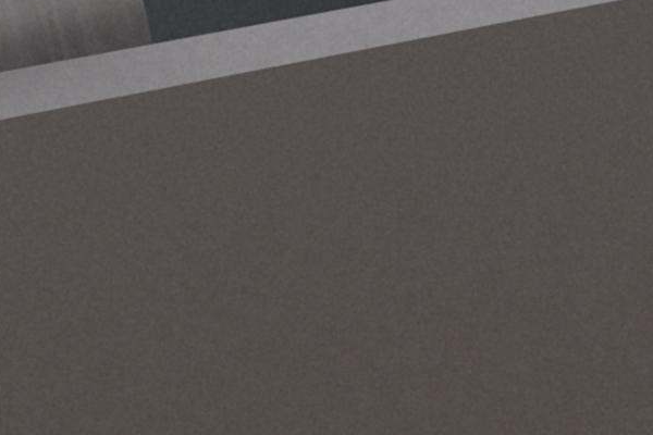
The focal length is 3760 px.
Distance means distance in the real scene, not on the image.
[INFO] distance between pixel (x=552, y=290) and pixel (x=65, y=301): 4.5 cm
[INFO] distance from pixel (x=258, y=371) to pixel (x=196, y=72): 2.2 cm
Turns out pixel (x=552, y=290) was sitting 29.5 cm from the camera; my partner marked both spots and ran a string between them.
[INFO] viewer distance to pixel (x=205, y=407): 27.6 cm
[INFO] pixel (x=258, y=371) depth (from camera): 27.8 cm
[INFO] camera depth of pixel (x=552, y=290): 29.5 cm
